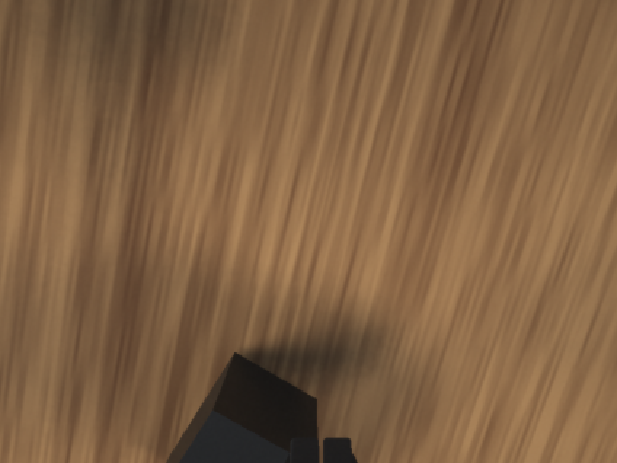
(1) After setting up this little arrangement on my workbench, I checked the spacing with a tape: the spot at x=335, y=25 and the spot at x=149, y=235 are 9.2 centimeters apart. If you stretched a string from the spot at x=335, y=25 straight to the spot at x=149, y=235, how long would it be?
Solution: 9.2 centimeters
